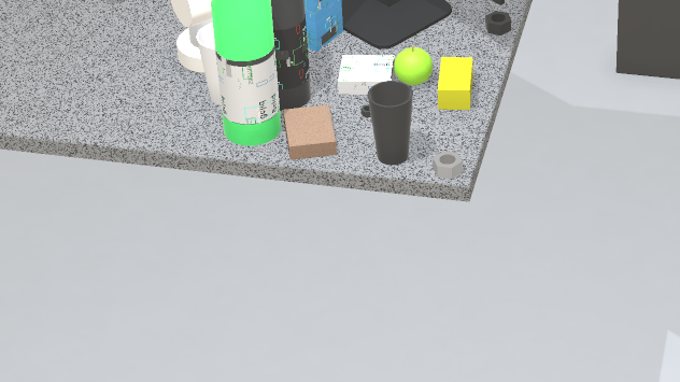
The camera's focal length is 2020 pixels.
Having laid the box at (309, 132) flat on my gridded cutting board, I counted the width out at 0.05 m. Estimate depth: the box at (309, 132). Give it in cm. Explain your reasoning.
Actual size = 5.0 cm (as stated)
Edge pixels: (286, 134), (332, 129)
Apparent size = sqrt((332 - 286)^2 + (134 - 129)^2) = 46 px
Distance from the camera = focal length * actual size / apparent size = 2020 * 5.0 / 46 = 219.6 cm
